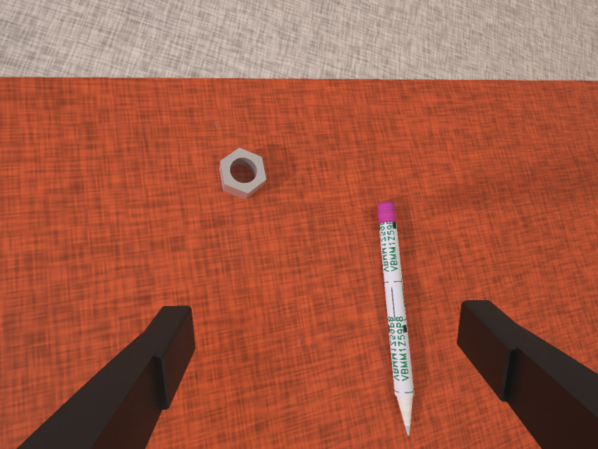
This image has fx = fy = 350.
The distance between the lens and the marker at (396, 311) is 224mm.
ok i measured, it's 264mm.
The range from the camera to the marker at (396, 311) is 264mm.
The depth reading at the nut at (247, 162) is 261mm.
